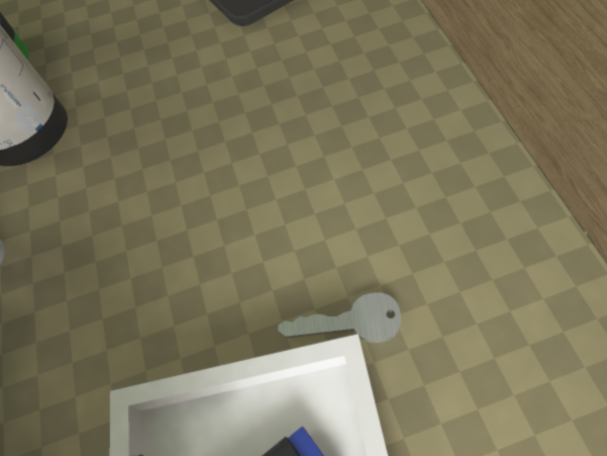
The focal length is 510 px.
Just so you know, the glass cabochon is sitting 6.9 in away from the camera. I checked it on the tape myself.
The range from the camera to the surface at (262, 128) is 11.4 in.
